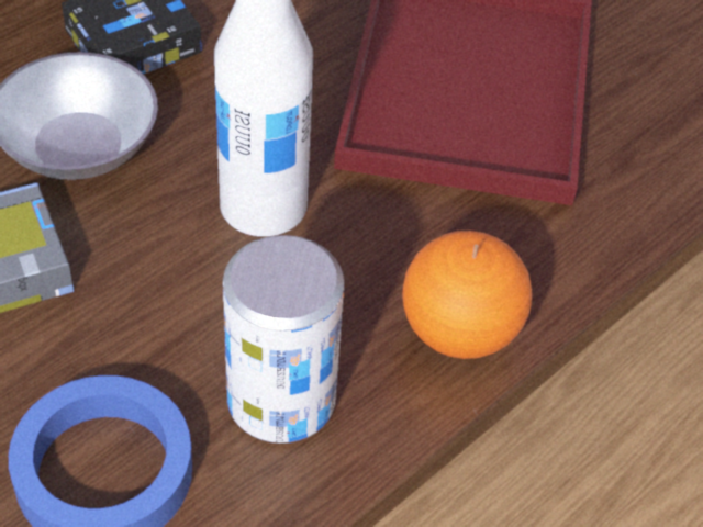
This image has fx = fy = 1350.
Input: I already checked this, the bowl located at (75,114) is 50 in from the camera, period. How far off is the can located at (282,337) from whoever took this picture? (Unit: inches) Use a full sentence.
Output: Relative to the camera, the can located at (282,337) sits at a depth of 37 in.
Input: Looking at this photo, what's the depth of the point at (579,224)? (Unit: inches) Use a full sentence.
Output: In camera coordinates, the point at (579,224) has a depth of 48 in.
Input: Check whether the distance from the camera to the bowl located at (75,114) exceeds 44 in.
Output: Yes.
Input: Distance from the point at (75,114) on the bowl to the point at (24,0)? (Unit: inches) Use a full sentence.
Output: The segment joining the point at (75,114) on the bowl and the point at (24,0) has a length of 7 in.
